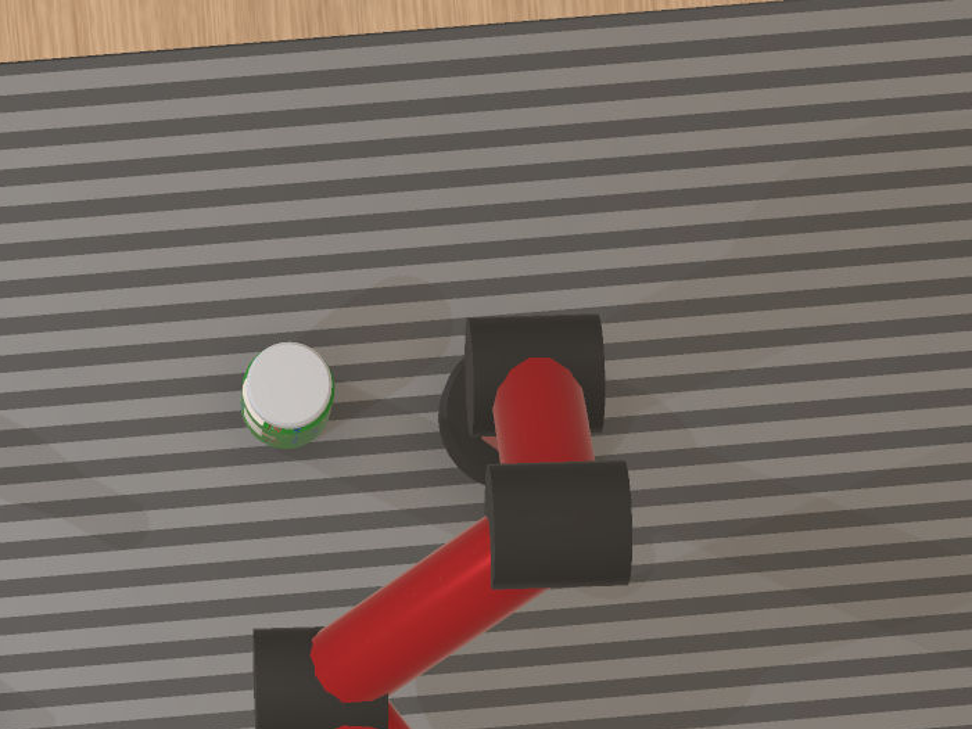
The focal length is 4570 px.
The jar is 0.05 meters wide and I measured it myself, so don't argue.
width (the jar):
0.05 meters
